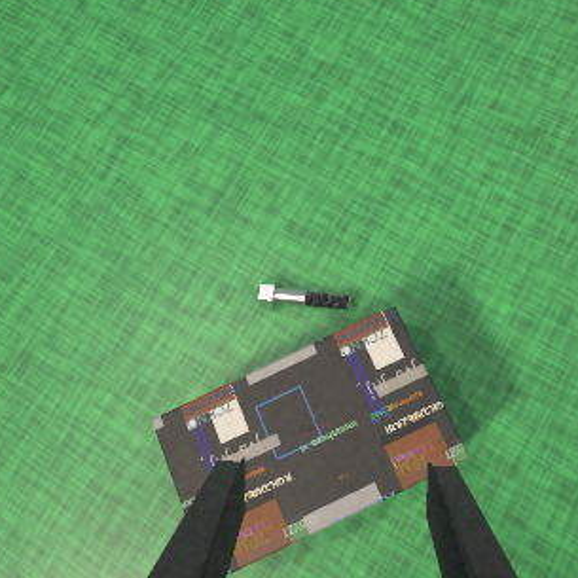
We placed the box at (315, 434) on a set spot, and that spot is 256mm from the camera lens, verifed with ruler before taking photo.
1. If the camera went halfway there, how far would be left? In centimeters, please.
12.8 cm.
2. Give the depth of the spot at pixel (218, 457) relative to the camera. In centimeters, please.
26 cm.
